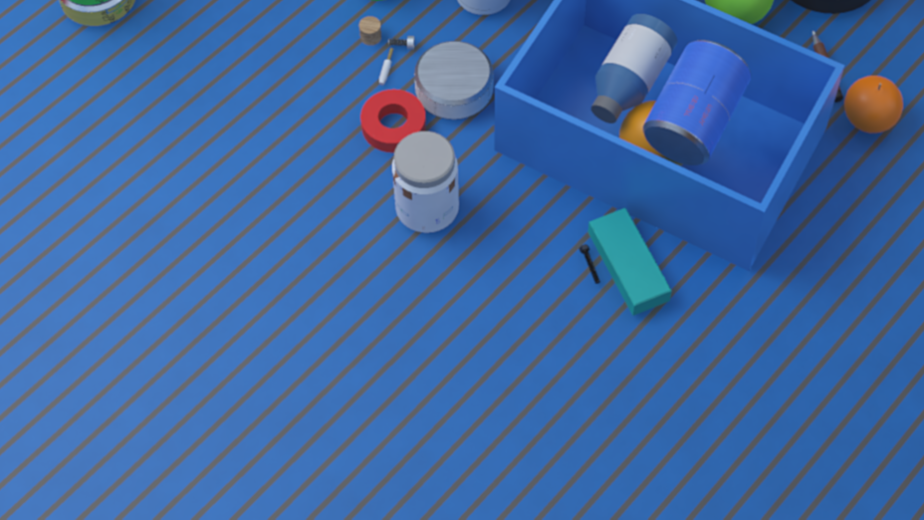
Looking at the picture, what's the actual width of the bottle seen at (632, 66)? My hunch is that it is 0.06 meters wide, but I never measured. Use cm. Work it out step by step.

Distance ≈ 178.6 cm
Opposite edges: (607, 56), (652, 83)
Apparent size = √((652 - 607)² + (83 - 56)²) = 52 px
Focal length ≈ 1730 px
Real size = distance × apparent size / focal length = 178.6 × 52 / 1730 = 5.4 cm
